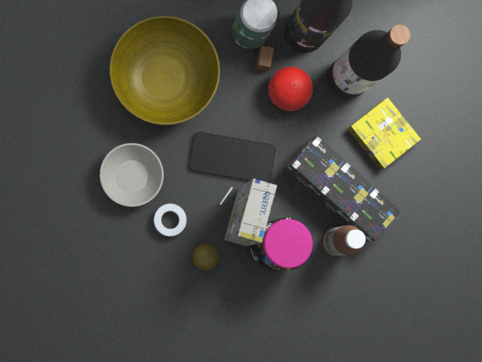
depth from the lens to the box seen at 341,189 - 5.1 ft
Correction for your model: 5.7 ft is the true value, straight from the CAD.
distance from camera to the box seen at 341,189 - 5.7 ft
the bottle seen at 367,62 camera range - 5.3 ft
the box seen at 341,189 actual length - 0.7 ft
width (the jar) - 0.3 ft
